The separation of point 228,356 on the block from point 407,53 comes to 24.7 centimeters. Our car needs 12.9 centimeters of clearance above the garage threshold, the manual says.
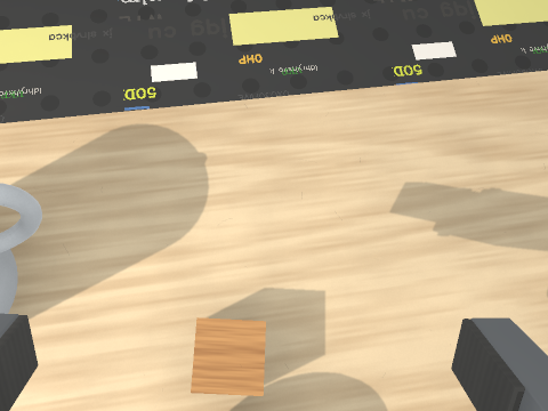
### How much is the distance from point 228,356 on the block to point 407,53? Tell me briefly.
From what you told me, 24.7 centimeters.

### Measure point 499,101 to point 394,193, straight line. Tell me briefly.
I get 10.9 centimeters.

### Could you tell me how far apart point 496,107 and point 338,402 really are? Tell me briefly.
I get 22.6 centimeters.

